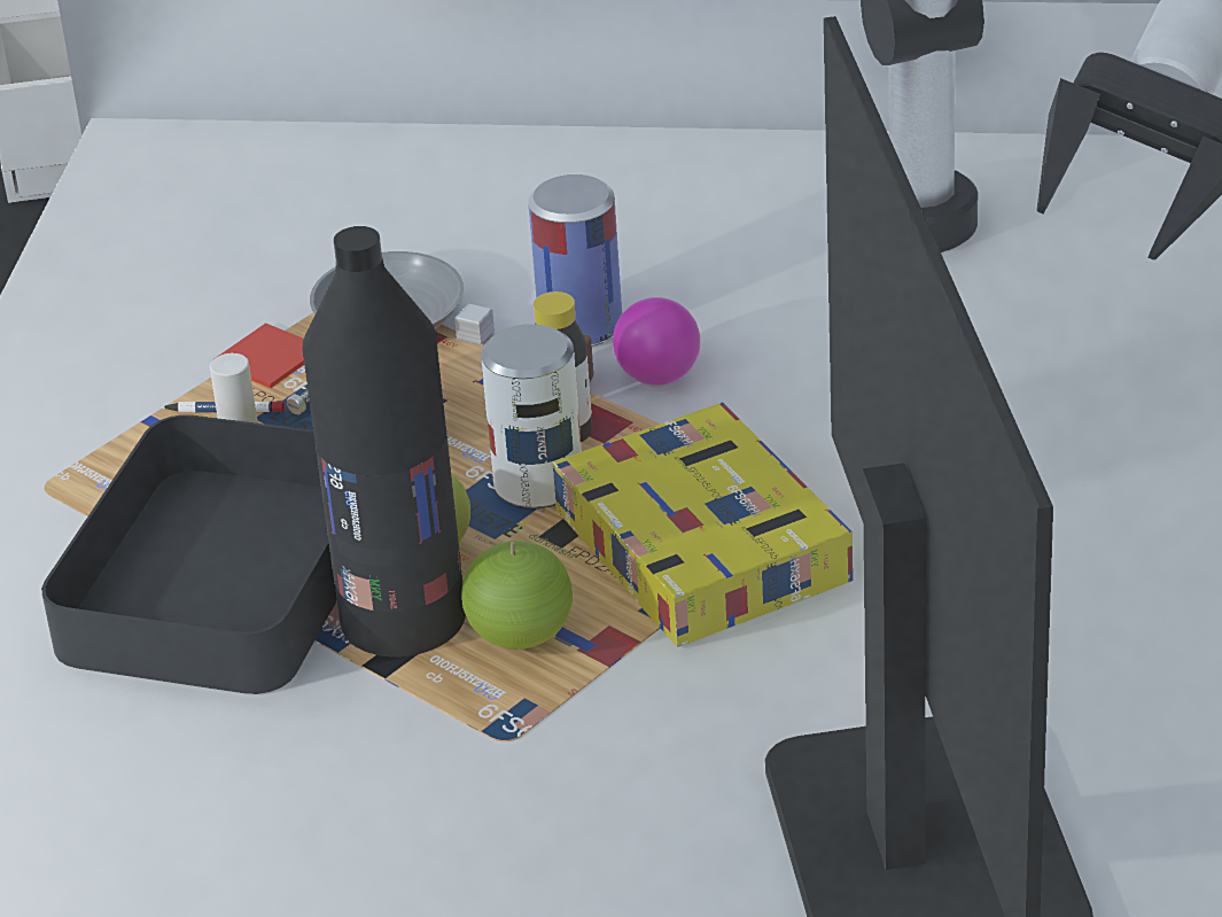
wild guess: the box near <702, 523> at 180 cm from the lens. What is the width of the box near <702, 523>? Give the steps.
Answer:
Distance ≈ 225.6 cm
Edge pixels: (601, 559), (803, 483)
Size in the image = √((803 − 601)² + (559 − 483)²) = 216 px
Focal length ≈ 3210 px
Real size = distance × size in the image / focal length = 225.6 × 216 / 3210 = 15.2 cm
